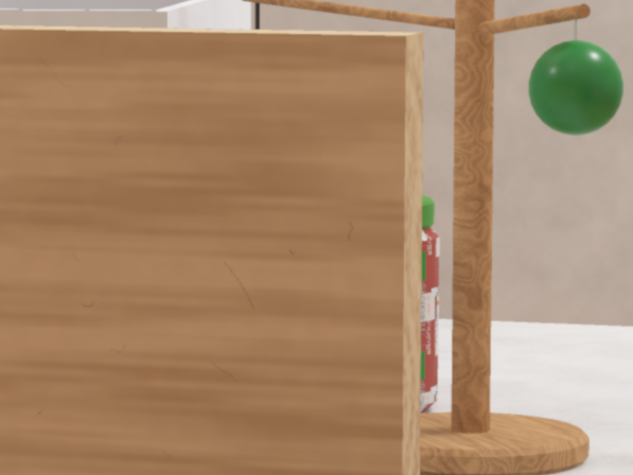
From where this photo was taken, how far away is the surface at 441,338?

76.8 in

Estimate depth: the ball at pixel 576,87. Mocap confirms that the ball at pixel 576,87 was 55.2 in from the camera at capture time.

55.2 in

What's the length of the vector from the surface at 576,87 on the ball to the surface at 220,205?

24.1 in

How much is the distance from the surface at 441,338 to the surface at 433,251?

11.7 in

